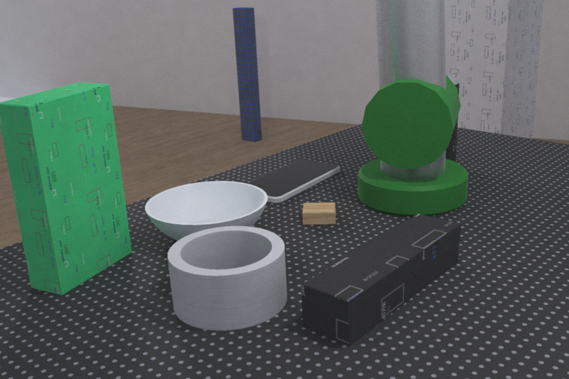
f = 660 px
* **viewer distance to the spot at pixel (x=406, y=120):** 69.2 cm
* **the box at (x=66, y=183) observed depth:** 57.5 cm
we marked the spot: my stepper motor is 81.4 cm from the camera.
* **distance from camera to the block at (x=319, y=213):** 70.5 cm
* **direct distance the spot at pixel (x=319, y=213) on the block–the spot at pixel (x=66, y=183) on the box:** 26.3 cm
